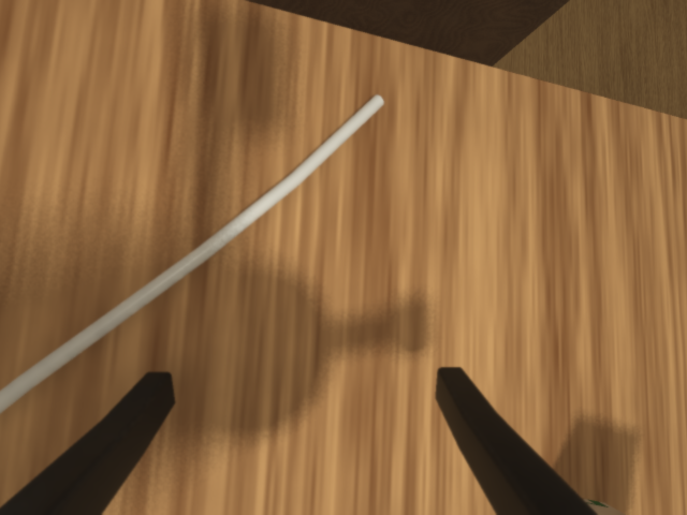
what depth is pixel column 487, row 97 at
Approximately 19.4 cm

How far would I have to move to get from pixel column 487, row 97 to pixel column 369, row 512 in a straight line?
Approximately 20.7 cm

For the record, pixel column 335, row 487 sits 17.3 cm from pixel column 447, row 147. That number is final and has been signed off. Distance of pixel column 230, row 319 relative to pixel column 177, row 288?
Approximately 2.5 cm

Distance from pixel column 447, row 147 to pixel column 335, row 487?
17.3 cm

